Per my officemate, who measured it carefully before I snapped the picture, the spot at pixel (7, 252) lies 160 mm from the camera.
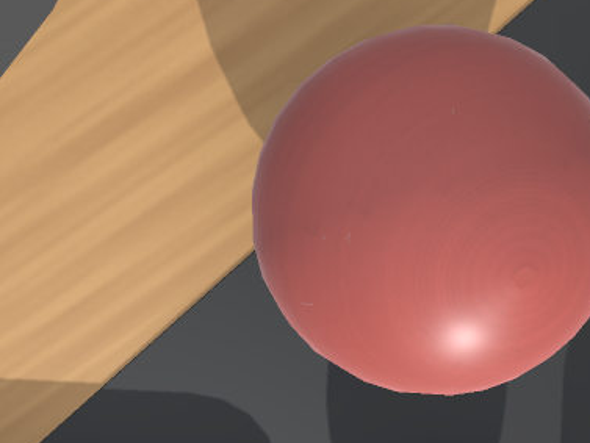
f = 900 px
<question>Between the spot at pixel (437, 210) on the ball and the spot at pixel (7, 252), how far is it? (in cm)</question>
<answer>8.2 centimeters</answer>
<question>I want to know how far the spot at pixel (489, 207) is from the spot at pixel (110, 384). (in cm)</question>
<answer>8.9 centimeters</answer>
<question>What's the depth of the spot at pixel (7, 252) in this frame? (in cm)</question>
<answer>16 centimeters</answer>
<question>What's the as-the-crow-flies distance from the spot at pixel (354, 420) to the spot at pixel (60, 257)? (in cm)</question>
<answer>7.2 centimeters</answer>
